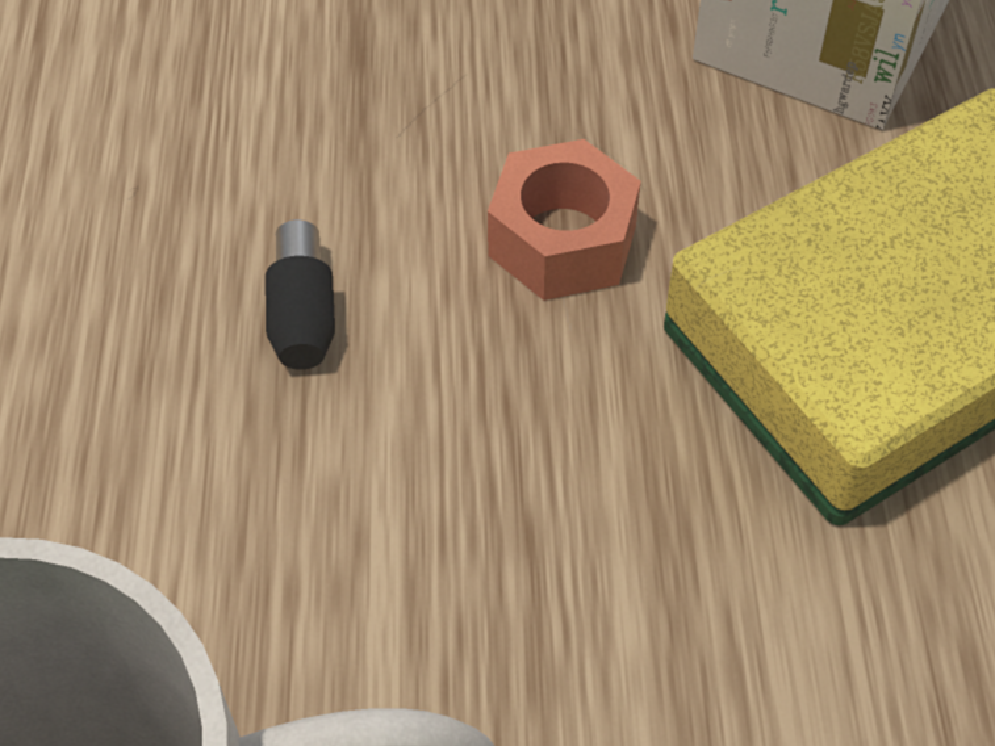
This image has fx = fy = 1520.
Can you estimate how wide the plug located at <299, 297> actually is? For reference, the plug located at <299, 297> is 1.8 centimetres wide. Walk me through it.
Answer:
Real size = 1.8 cm (from the question)
Answer: 1.8 cm
